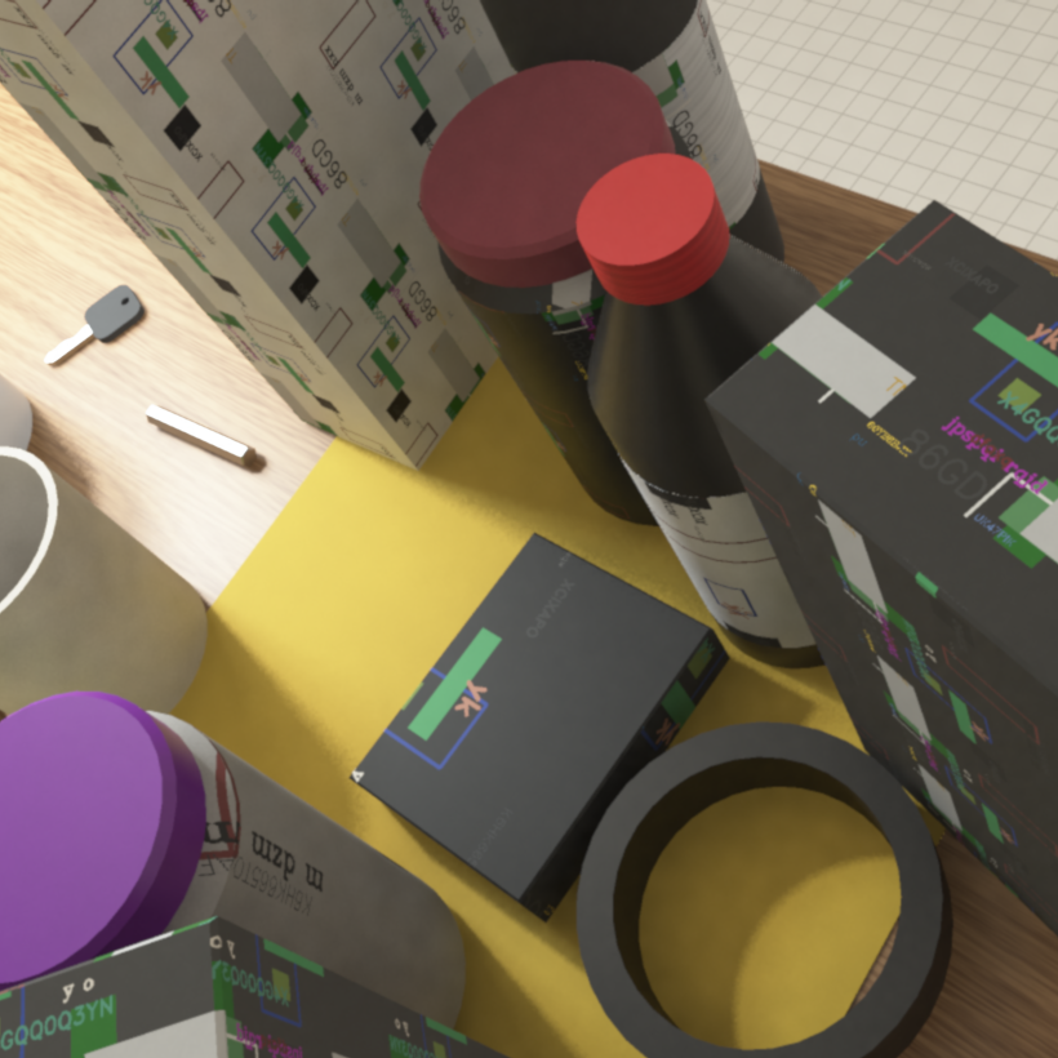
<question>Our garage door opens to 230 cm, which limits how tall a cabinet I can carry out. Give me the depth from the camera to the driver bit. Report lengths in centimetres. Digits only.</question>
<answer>53</answer>
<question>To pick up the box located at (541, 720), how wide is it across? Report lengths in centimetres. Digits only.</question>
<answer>9</answer>
